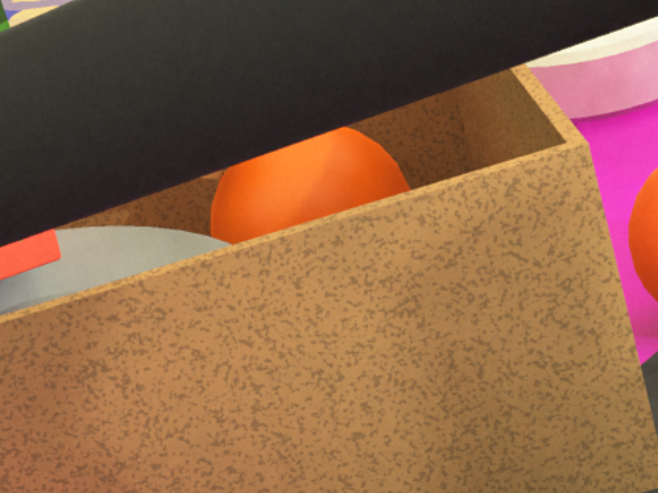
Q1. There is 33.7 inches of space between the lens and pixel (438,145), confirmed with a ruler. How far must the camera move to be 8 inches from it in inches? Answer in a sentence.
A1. It works out to 25.7 inches.

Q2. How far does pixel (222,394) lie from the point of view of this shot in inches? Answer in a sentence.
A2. The depth is 23.7 inches.

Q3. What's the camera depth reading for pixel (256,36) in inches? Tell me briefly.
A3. 14.5 inches.

